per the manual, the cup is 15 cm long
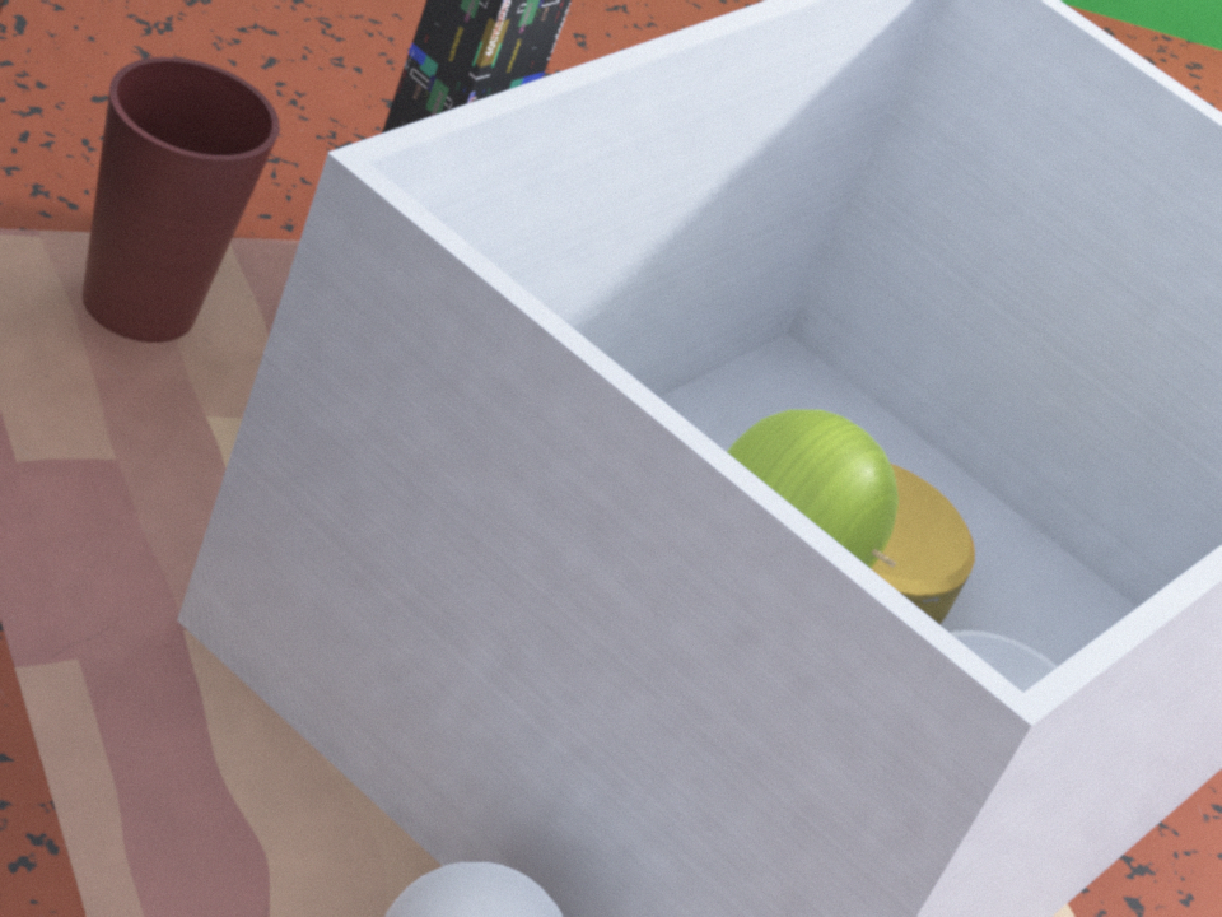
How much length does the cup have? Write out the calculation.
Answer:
True size ≈ 15.0 cm (as stated)
Answer: 15.0 cm
